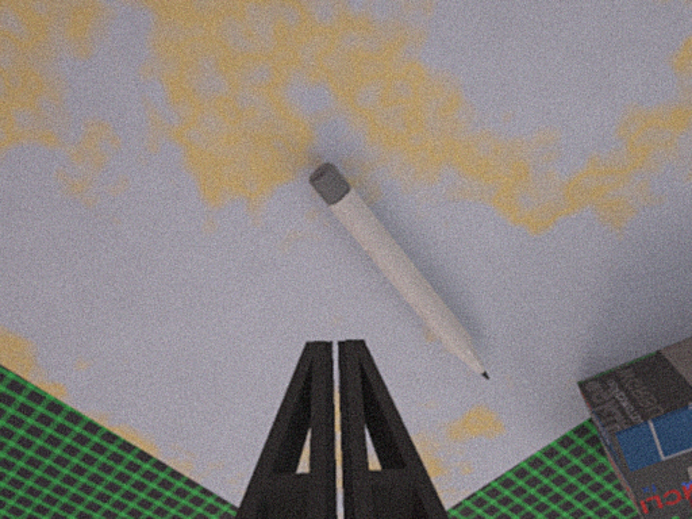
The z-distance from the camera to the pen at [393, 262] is 187 mm.
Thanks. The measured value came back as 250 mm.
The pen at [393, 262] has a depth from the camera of 250 mm.
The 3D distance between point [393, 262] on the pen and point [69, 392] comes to 196 mm.
